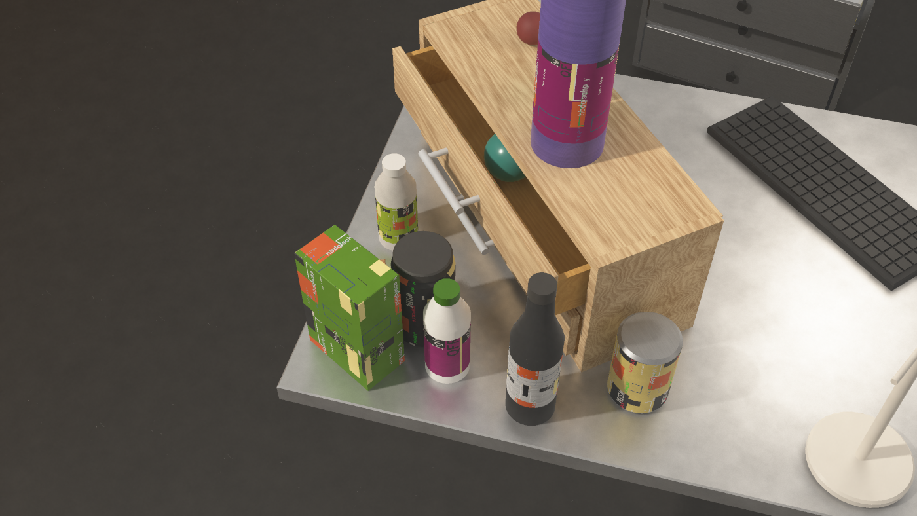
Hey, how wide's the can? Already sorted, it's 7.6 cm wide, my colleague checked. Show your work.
Real span = 7.6 cm (your figure)
So the width is 7.6 cm.
